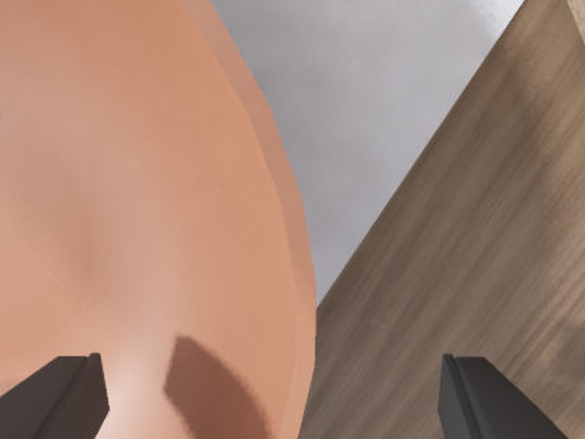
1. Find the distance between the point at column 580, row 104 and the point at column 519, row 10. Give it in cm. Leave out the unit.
2.2
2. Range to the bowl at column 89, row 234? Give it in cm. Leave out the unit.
12.6
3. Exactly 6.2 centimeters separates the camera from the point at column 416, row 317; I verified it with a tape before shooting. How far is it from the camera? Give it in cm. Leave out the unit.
6.2
